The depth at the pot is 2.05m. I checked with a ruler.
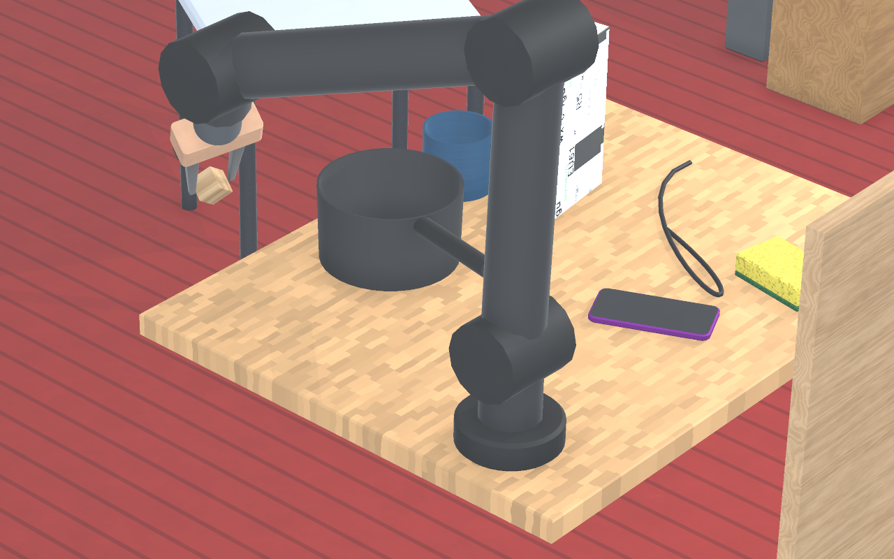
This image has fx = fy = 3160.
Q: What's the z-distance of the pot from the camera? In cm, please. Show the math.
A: Distance from the camera ≈ 205.0 cm (given)
No estimate is needed, so the answer is 205.0 cm.
